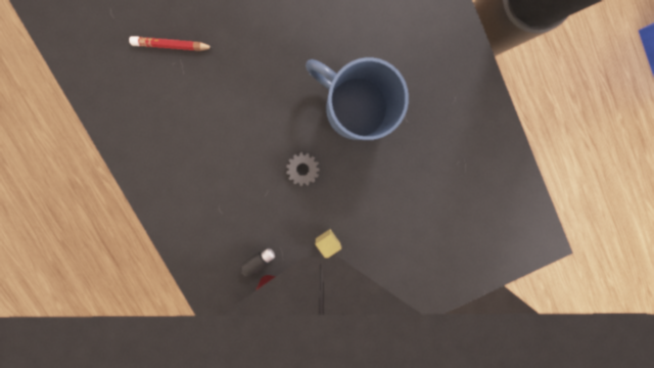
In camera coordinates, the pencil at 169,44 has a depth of 398 mm.
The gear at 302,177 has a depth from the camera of 422 mm.
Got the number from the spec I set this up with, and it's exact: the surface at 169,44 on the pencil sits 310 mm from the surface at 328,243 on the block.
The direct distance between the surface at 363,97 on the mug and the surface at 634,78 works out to 1392 mm.
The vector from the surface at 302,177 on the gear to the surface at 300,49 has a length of 158 mm.
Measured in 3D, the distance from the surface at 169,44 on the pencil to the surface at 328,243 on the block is 310 mm.
